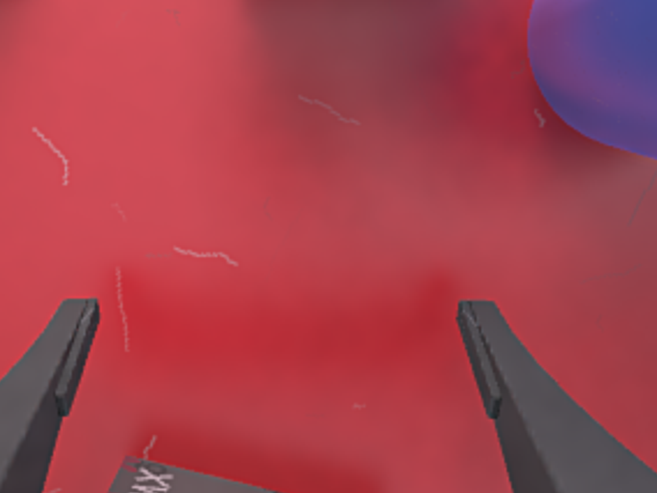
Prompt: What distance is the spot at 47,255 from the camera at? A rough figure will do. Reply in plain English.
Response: The scene depth at the spot at 47,255 is 6 inches.

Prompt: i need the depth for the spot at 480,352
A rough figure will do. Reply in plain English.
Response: The spot at 480,352 is at a depth of 6 inches.

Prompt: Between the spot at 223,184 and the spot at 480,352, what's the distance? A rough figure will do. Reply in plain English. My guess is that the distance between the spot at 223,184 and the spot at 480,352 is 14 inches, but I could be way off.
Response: The distance from the spot at 223,184 to the spot at 480,352 is 3 inches.

